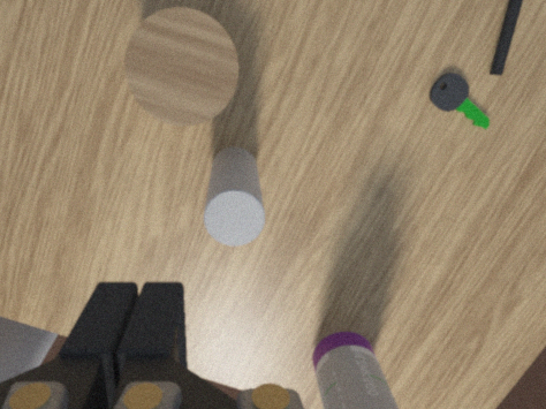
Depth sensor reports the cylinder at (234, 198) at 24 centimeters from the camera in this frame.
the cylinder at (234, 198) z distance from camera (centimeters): 24
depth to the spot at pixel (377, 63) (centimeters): 31.6
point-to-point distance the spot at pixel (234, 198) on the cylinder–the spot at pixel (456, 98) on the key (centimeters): 18.4
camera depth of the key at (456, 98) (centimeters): 32.4
